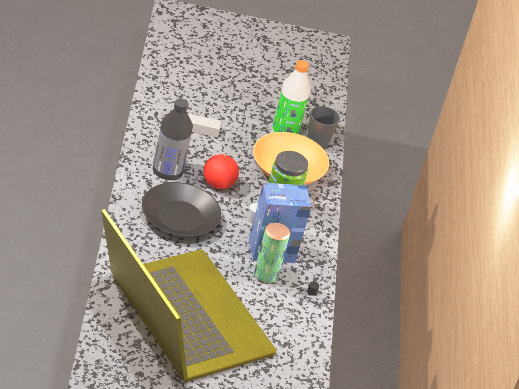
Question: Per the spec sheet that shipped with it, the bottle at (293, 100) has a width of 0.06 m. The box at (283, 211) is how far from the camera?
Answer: 3.3 m

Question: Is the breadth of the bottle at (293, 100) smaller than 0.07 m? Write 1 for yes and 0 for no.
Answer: 1

